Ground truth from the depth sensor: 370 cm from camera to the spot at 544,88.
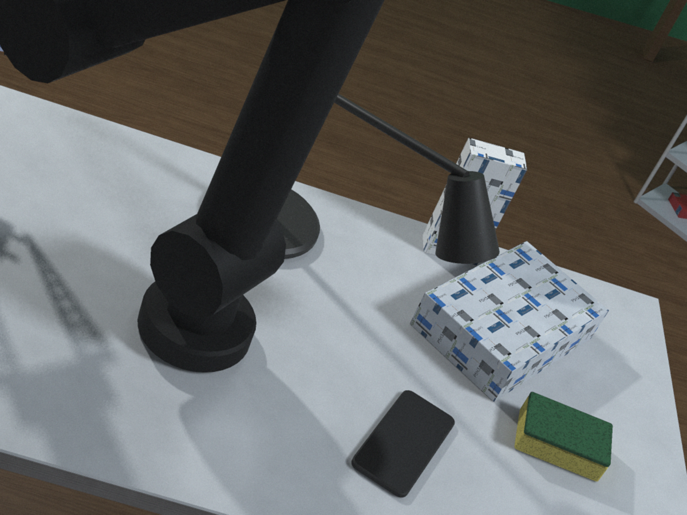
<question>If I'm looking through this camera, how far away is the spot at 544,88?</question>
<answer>370 cm</answer>
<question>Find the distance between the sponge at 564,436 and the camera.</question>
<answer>133.6 cm</answer>
